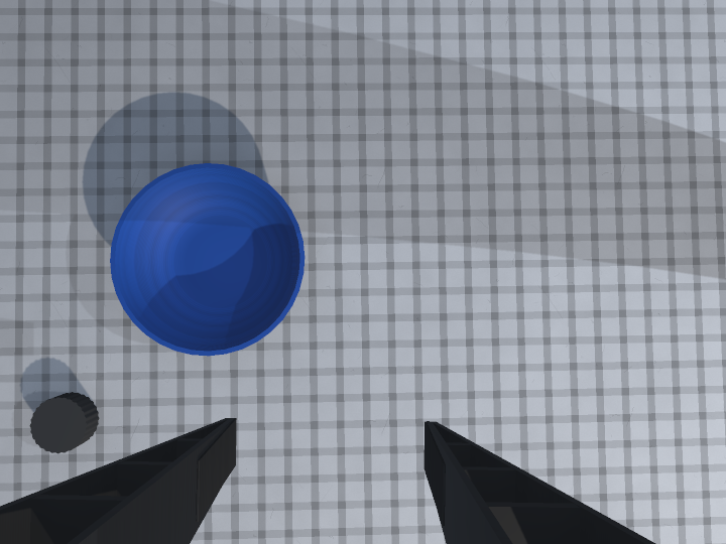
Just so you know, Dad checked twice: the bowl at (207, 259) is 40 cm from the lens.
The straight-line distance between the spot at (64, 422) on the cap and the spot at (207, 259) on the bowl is 17 cm.
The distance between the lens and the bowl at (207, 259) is 40 cm.
